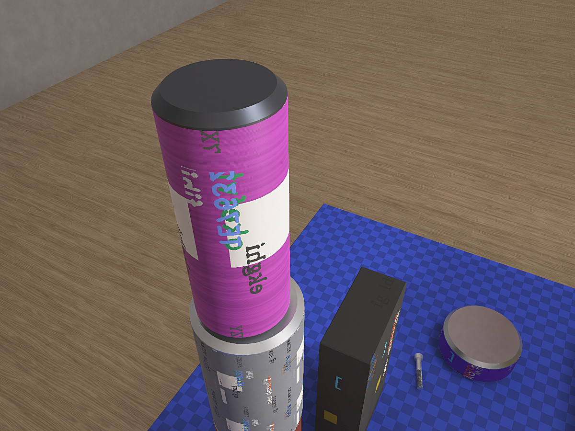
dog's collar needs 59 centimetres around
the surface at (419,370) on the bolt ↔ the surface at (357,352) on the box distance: 21 centimetres
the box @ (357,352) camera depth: 37 centimetres
